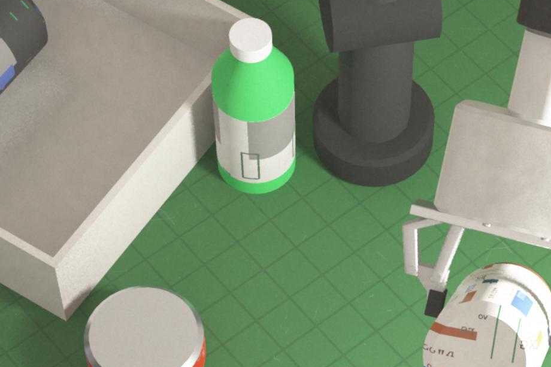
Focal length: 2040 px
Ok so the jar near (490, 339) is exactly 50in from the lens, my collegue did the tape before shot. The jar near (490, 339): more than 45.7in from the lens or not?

yes

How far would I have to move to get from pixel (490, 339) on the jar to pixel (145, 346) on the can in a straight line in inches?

18.4in

